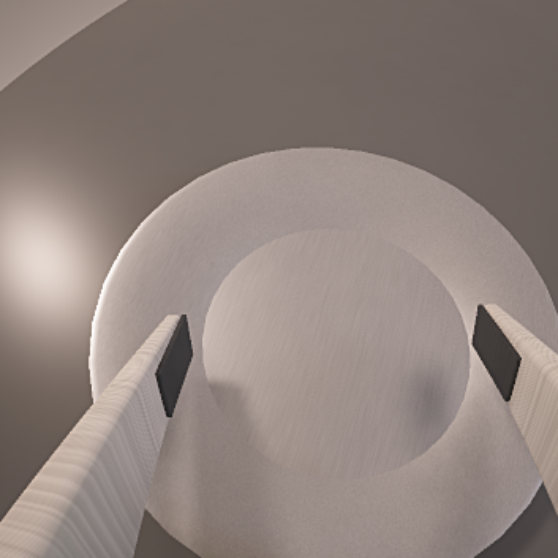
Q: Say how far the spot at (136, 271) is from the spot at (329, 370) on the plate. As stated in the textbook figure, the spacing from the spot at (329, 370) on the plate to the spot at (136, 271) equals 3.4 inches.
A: 3.4 inches
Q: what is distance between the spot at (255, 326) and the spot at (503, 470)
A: 4.4 inches
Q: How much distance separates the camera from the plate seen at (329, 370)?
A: 6.6 inches
